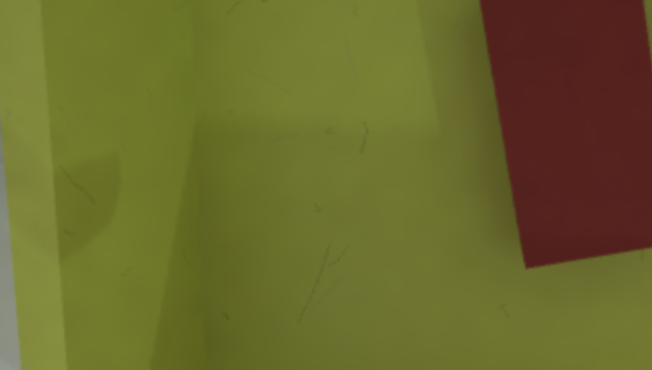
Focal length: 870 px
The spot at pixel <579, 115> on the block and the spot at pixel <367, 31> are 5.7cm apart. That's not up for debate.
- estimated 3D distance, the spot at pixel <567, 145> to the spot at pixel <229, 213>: 8.8cm.
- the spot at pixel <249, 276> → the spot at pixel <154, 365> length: 3.9cm.
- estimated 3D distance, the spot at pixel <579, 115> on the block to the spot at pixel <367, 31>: 5.7cm.
